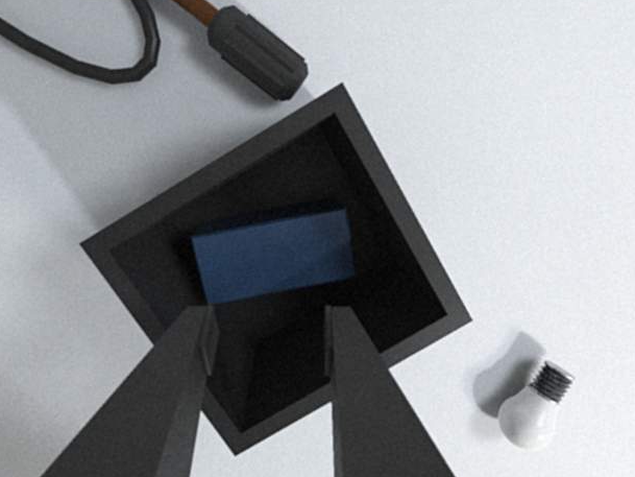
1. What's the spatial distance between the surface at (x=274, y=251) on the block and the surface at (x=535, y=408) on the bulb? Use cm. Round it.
Approximately 16 cm
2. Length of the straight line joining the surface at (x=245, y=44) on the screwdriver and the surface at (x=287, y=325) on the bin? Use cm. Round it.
Approximately 14 cm
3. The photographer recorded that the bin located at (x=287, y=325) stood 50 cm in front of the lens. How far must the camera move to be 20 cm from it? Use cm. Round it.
30 cm
